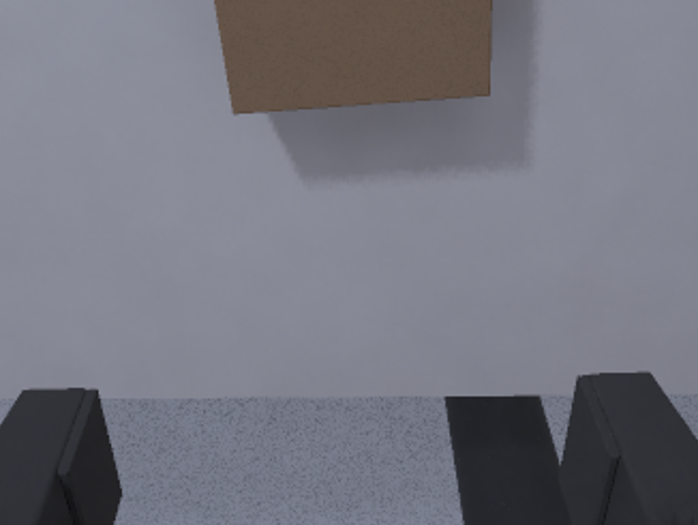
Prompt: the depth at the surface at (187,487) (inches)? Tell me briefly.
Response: The camera is 57.3 inches from the surface at (187,487).

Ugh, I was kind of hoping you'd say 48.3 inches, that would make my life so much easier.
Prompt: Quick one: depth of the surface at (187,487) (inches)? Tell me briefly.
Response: Its depth is about 57.3 inches.

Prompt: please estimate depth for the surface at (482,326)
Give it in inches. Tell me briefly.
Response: Looks like 17.7 inches.

